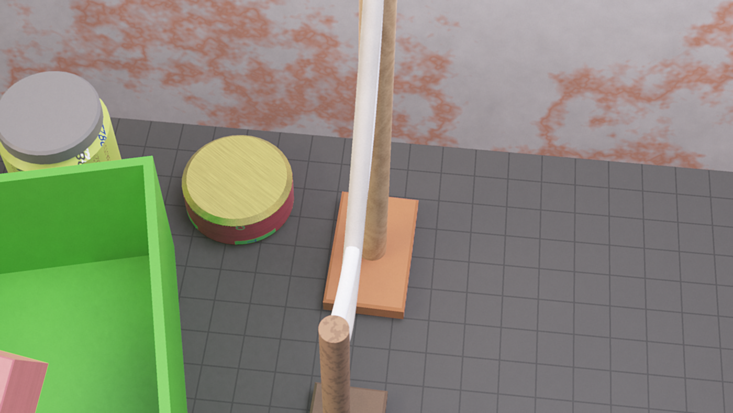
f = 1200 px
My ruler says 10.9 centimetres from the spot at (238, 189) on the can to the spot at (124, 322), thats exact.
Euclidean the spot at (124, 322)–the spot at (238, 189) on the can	10.9 centimetres.
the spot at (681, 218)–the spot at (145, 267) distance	35 centimetres.
